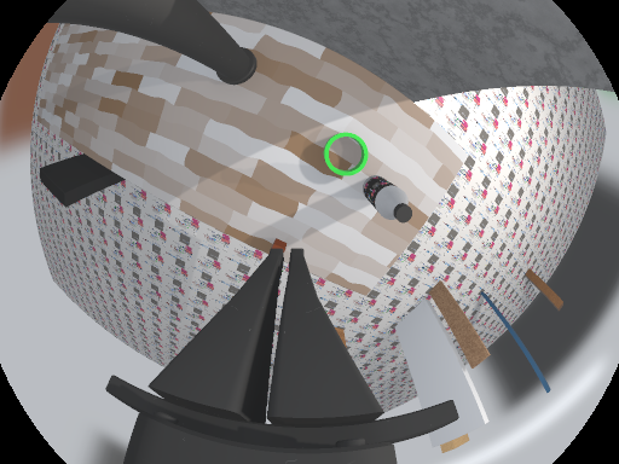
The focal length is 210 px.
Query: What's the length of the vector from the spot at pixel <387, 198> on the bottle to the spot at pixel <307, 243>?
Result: roughly 24.9 cm
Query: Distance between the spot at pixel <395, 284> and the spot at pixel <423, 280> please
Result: roughly 29.5 cm
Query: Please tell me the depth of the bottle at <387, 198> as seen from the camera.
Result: roughly 34.2 cm
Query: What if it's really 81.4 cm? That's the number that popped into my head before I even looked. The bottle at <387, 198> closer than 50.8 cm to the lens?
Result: yes
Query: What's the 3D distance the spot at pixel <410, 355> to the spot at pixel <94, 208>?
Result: roughly 356.1 cm
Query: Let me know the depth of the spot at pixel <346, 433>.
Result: roughly 2.7 cm
